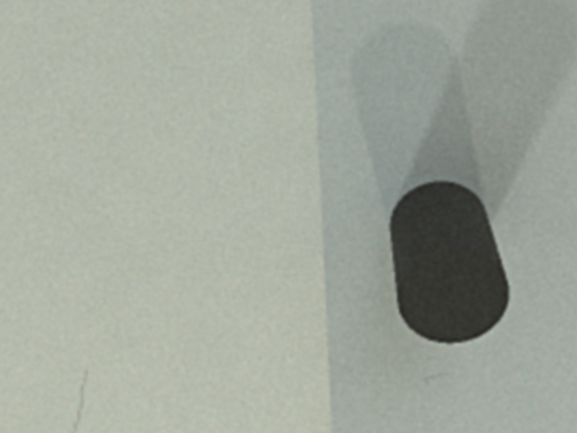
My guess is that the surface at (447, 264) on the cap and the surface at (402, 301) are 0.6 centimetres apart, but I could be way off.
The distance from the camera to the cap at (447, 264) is 14.5 centimetres.
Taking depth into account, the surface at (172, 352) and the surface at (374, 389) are 4.1 centimetres apart.
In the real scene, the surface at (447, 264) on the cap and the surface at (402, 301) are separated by 1 centimetre, point to point.
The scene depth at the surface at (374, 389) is 18.9 centimetres.
